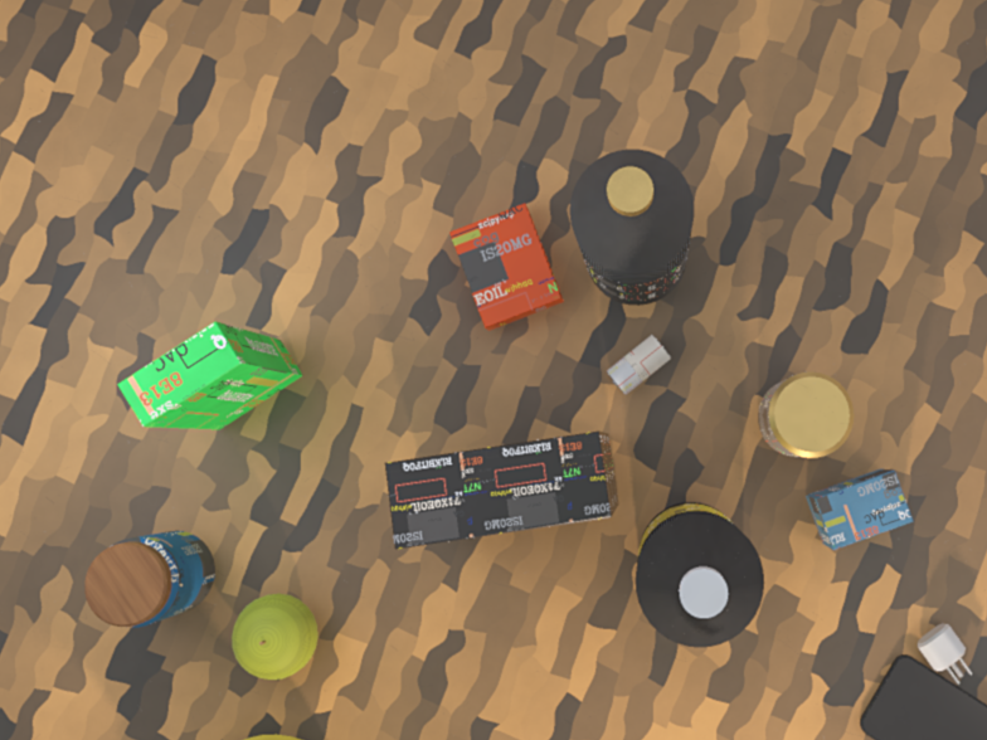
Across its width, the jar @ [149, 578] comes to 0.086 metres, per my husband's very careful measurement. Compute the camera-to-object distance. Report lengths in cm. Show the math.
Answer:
Actual size ≈ 8.6 cm, as given
Endpoints: (135, 538), (164, 618)
Size in pixels = √((164 − 135)² + (618 − 538)²) = 85 px
Focal length ≈ 1370 px
Depth = focal length × actual size ÷ size in pixels = 1370 × 8.6 ÷ 85 = 138.6 cm
